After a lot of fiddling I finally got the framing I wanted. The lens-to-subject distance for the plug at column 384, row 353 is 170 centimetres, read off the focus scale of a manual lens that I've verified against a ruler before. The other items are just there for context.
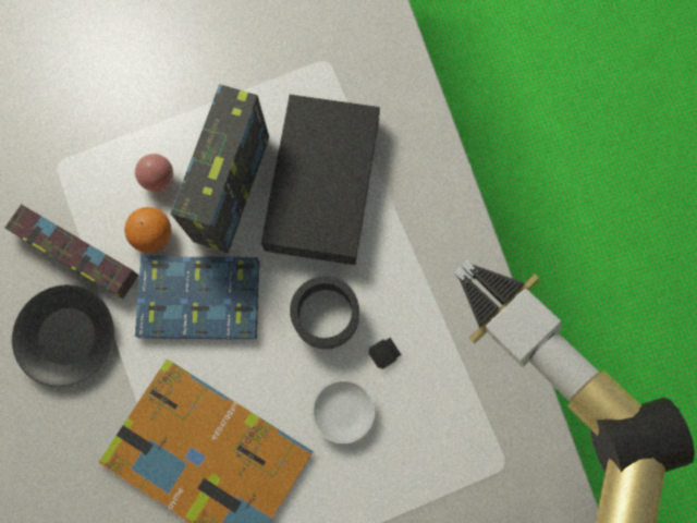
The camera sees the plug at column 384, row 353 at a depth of 170 centimetres.
